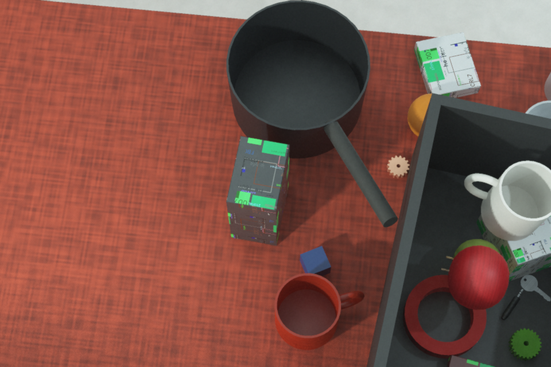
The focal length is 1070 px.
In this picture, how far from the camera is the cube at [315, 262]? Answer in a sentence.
The cube at [315, 262] sits 1.48 m from the camera.
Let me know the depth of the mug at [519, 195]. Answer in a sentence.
Relative to the camera, the mug at [519, 195] sits at a depth of 1.43 m.
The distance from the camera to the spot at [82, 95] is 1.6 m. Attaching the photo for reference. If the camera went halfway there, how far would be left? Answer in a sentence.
It works out to 0.8 m.
